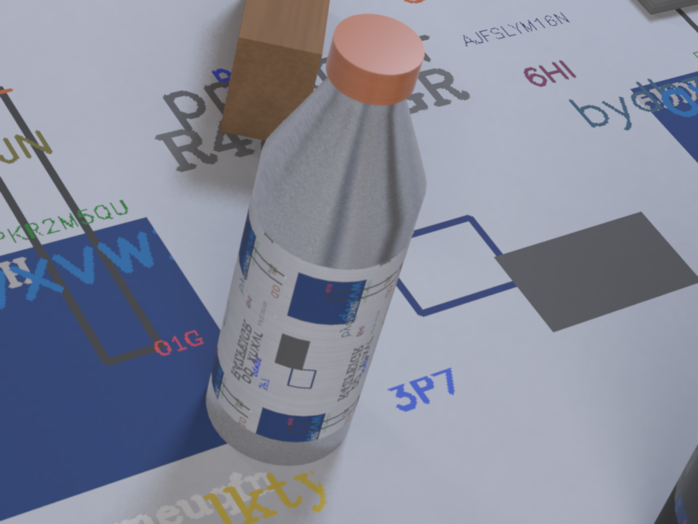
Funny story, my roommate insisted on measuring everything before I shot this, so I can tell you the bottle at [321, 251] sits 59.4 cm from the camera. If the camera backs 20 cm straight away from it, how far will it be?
79.4 cm
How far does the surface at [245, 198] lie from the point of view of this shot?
77.4 cm
